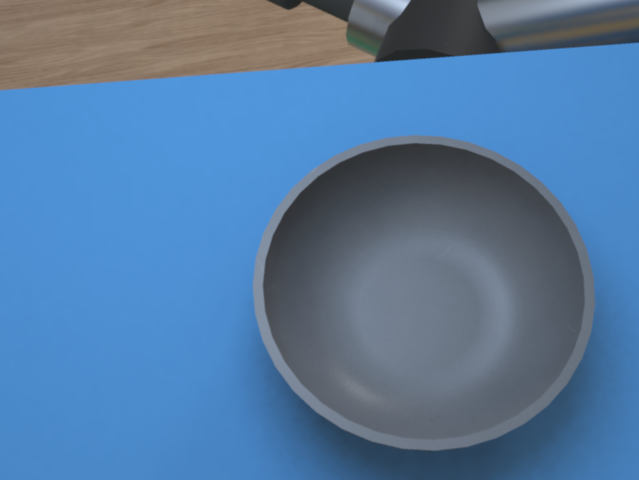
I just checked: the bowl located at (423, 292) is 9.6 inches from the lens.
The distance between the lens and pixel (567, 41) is 19.8 inches.
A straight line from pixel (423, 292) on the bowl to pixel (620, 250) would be 2.1 inches long.
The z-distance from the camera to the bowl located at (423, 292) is 9.6 inches.
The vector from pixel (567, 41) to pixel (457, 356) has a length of 12.3 inches.
